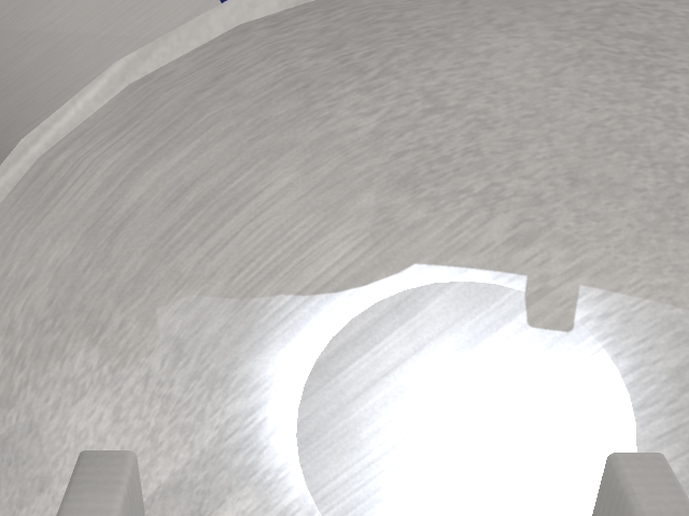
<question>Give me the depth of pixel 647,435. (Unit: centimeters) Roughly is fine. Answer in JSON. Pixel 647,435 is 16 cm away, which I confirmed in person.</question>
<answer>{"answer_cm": 16}</answer>
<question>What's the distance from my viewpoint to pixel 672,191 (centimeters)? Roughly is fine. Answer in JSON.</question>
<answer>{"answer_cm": 13}</answer>
